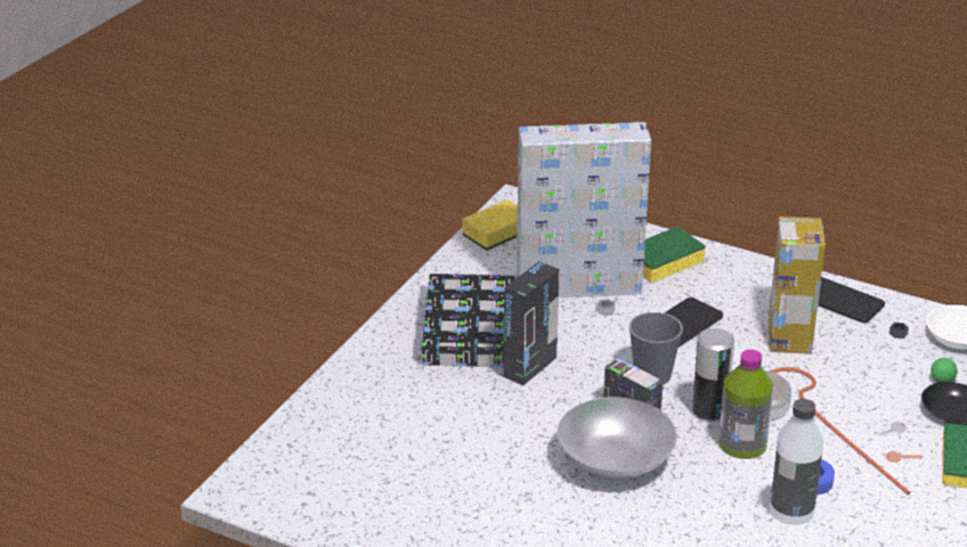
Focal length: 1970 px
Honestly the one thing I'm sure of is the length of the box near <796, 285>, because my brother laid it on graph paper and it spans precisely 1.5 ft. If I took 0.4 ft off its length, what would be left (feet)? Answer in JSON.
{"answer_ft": 1.1}
